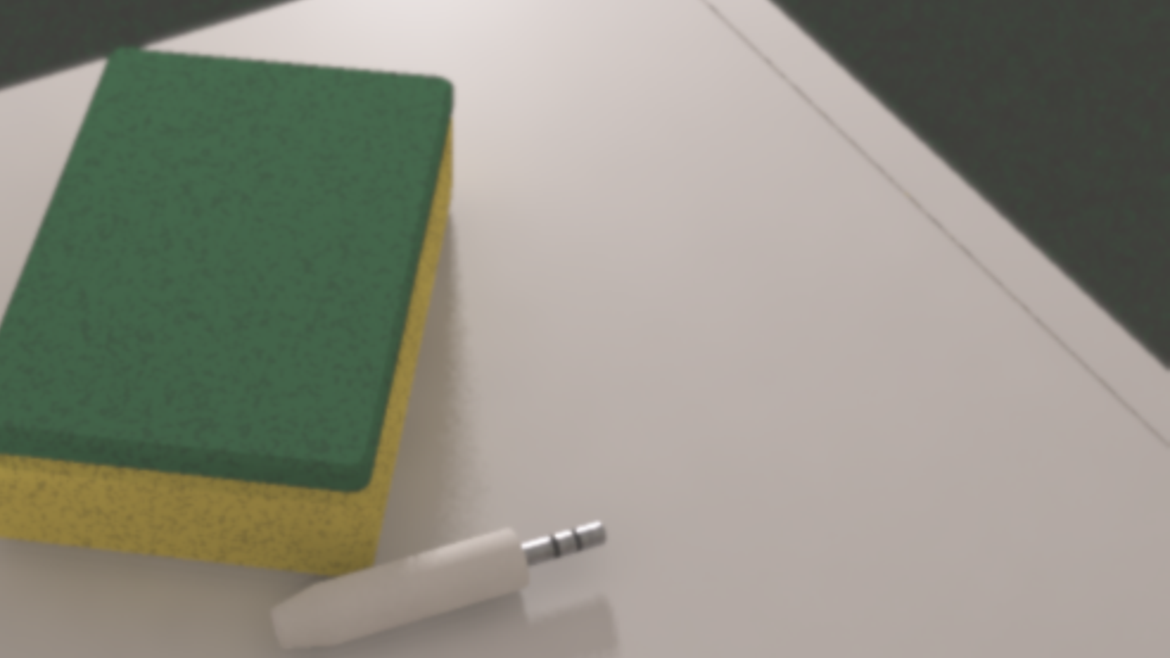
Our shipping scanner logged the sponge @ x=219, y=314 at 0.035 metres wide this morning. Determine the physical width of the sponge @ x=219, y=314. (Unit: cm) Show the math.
Real size = 3.5 cm (from the question)
So the width is 3.5 cm.
